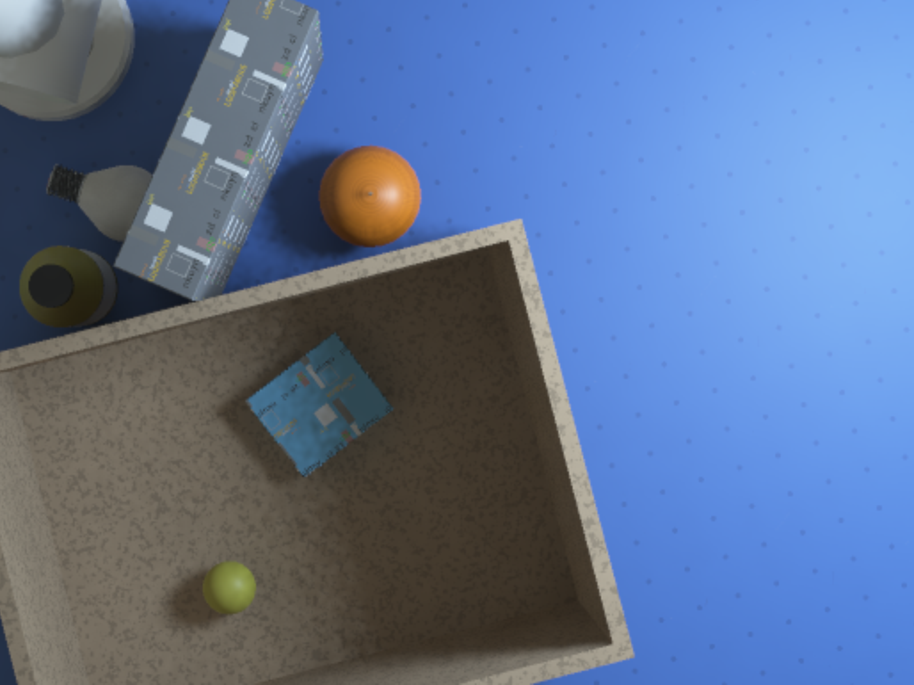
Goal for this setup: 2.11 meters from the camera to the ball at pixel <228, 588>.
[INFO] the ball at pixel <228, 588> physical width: 0.04 meters
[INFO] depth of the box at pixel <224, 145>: 1.38 meters
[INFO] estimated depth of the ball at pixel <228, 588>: 1.62 meters
